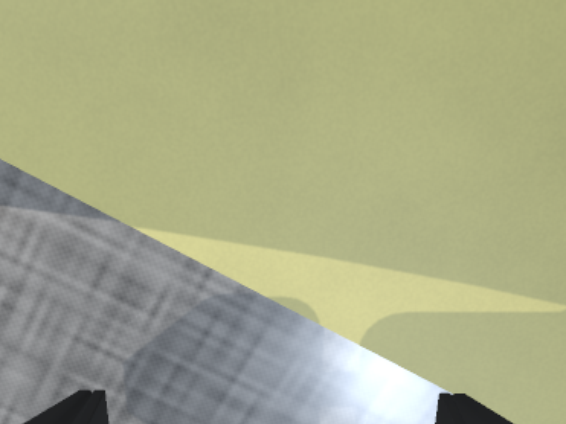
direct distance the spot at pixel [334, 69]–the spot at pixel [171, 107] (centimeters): 2.9
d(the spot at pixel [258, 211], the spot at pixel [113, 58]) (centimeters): 3.6
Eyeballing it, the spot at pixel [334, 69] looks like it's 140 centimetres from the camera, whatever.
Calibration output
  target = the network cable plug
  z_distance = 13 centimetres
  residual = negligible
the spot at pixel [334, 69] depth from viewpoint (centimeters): 10.1
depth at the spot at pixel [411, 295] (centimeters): 11.2
